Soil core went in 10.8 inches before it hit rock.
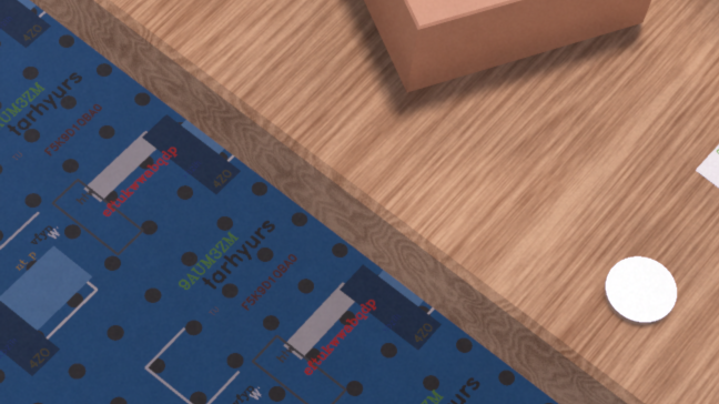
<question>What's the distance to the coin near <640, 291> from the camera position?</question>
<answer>The camera depth at the coin near <640, 291> is 17.1 inches.</answer>
